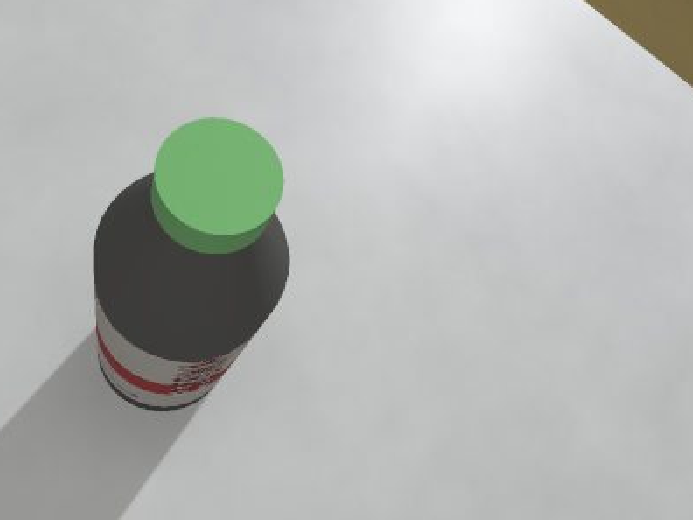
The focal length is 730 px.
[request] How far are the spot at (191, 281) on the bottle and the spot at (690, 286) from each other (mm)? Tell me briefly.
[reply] Somewhere around 344 millimetres.
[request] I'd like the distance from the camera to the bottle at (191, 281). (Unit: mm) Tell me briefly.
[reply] The camera is 188 millimetres from the bottle at (191, 281).
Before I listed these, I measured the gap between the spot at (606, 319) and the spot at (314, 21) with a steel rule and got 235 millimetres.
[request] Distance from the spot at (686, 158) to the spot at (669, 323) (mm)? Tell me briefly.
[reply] Straight line: 116 millimetres.
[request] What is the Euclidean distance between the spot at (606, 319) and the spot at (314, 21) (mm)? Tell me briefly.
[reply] Straight line: 235 millimetres.
